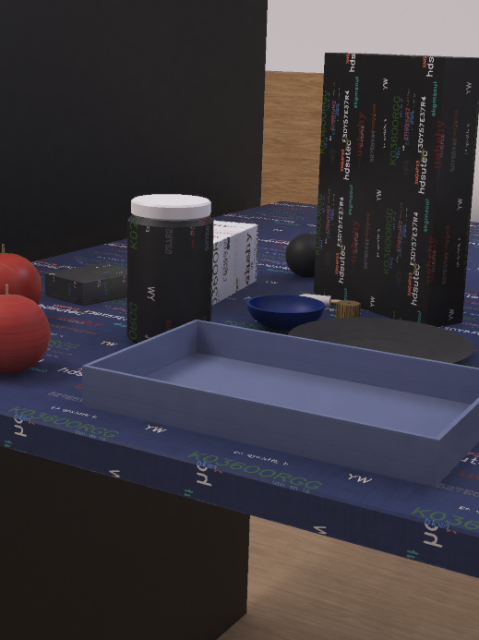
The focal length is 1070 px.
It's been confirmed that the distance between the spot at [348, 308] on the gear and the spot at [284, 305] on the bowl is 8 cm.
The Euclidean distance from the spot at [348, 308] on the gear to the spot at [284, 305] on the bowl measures 8 cm.
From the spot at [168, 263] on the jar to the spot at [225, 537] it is 139 cm.
